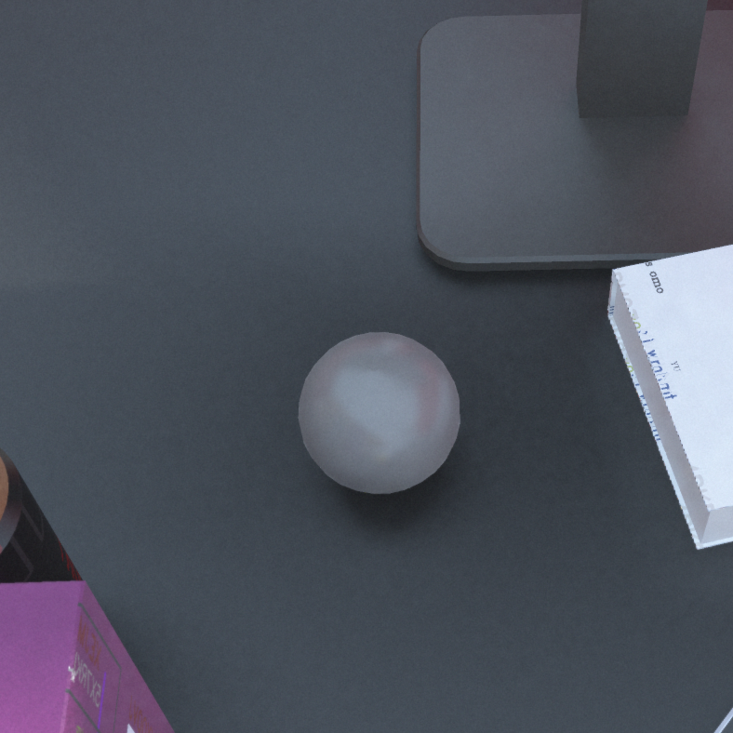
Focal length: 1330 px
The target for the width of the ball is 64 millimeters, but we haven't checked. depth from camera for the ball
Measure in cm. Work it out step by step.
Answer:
Physical span ≈ 6.4 cm
Edges: (299, 413), (459, 413)
Apparent span = 459 − 299 = 160 px
Depth = focal length × physical span ÷ apparent span = 1330 × 6.4 ÷ 160 = 53.2 cm
